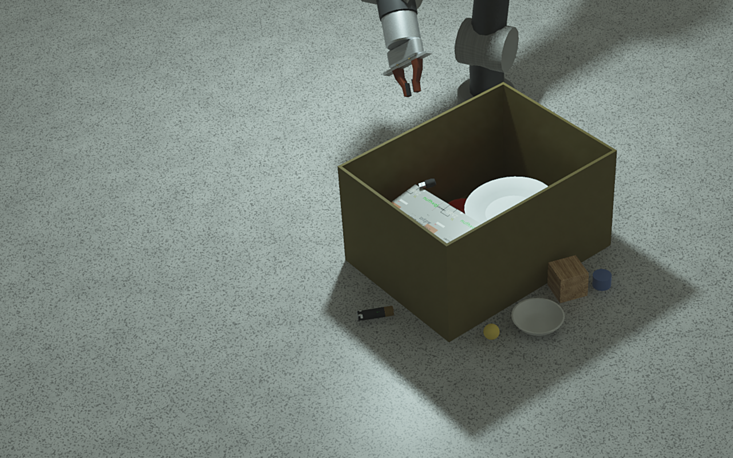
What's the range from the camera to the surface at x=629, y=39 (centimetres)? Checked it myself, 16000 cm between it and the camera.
Roughly 328 cm. The 16000 cm figure must have the wrong number or unit.
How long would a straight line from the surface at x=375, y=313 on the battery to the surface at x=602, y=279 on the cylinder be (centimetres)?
41 cm.
